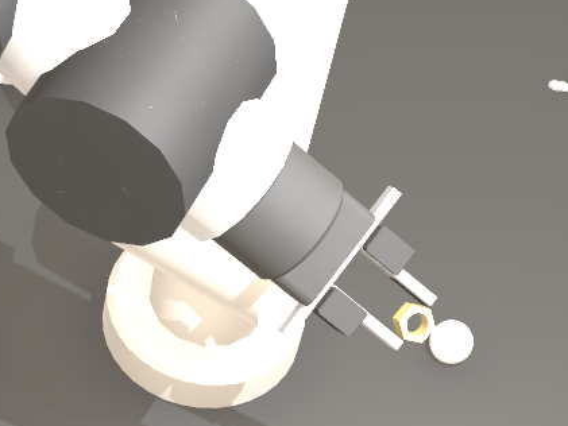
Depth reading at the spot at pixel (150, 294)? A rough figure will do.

192 cm

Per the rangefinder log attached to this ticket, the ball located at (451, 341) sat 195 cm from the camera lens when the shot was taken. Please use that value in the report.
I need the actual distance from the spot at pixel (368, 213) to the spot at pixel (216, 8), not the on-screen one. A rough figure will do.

14 cm

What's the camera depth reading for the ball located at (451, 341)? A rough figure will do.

195 cm

